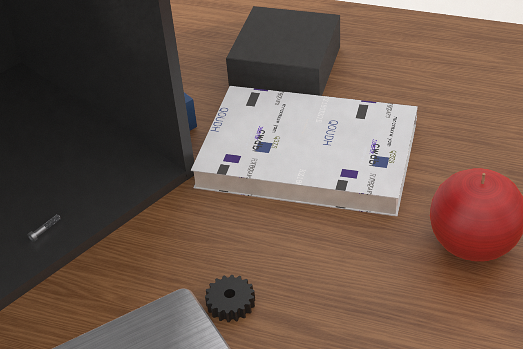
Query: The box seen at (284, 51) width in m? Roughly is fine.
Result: 0.12 m.
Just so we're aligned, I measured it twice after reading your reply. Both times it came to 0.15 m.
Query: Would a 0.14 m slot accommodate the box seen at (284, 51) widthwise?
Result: No.
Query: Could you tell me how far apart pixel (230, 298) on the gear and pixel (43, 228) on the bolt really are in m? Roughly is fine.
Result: 0.24 m.
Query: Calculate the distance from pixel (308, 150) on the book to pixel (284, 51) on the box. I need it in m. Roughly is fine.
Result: 0.18 m.
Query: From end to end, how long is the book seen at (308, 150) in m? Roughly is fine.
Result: 0.25 m.
